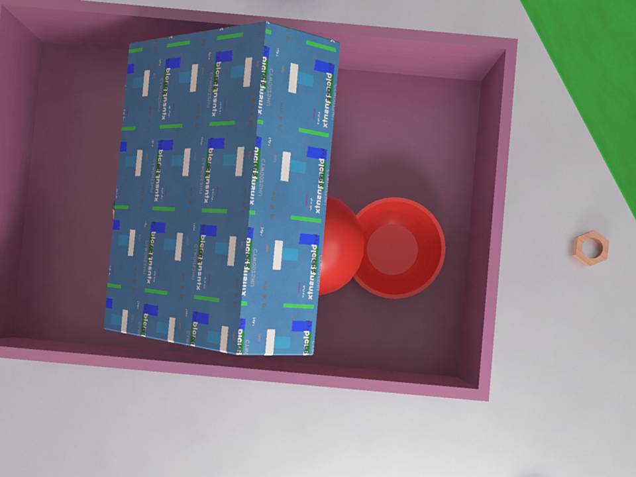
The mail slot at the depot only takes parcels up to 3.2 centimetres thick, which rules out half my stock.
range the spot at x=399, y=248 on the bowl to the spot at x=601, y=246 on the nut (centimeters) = 16
